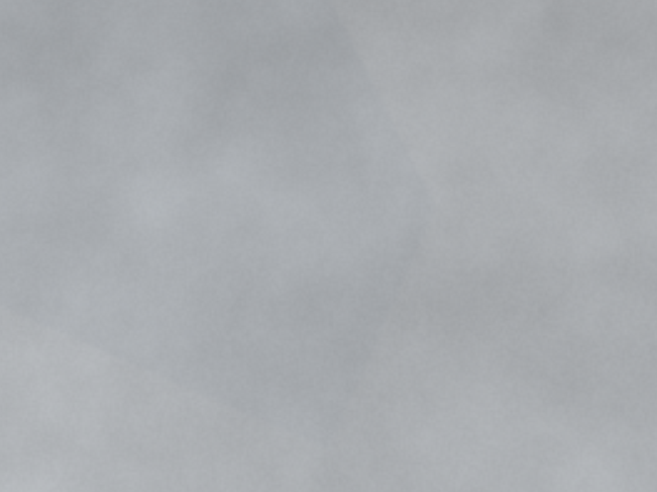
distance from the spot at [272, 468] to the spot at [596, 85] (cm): 11.8
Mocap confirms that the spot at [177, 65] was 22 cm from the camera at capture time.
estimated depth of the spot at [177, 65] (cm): 22
